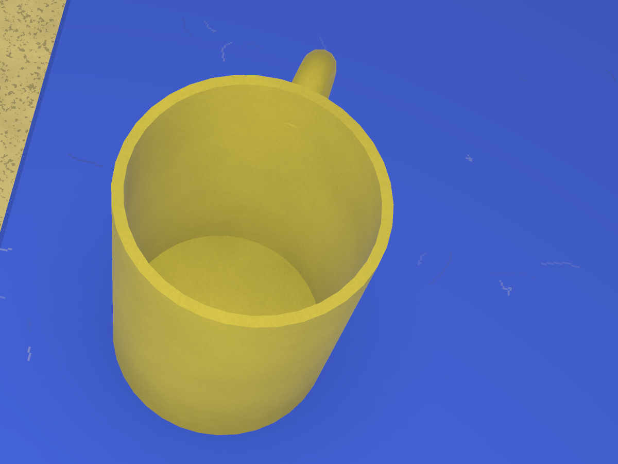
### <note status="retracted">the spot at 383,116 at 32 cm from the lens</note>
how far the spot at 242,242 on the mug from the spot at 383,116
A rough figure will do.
~8 cm

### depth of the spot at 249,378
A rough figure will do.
~29 cm

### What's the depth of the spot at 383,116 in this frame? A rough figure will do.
~40 cm

